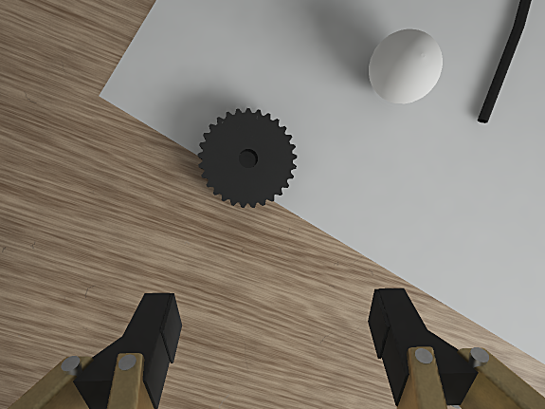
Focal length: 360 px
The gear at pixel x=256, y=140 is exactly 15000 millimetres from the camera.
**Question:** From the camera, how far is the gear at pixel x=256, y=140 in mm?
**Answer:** It looks closer to 205 millimetres, so I'd double-check that 15000 millimetres.

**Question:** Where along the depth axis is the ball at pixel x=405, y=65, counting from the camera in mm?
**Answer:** 191 millimetres

